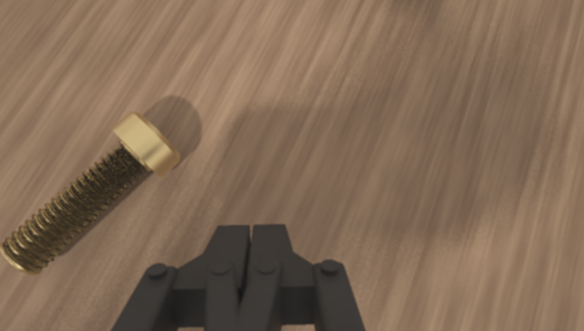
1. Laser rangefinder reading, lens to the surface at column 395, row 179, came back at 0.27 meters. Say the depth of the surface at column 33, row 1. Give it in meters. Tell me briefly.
0.282 m.
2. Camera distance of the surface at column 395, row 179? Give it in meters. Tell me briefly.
0.27 m from the camera.
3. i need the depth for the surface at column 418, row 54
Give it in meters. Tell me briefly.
The camera is 0.297 m from the surface at column 418, row 54.
